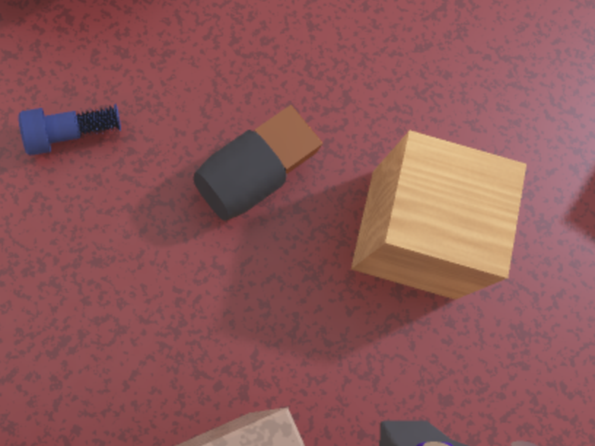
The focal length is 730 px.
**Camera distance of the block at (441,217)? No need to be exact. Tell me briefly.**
Looks like 19 cm.

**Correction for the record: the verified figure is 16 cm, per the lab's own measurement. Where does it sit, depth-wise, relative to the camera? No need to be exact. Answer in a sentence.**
The depth is 16 cm.

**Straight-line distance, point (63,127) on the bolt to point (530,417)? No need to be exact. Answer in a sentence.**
I get 13 cm.

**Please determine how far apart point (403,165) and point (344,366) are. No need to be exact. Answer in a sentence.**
I get 5 cm.

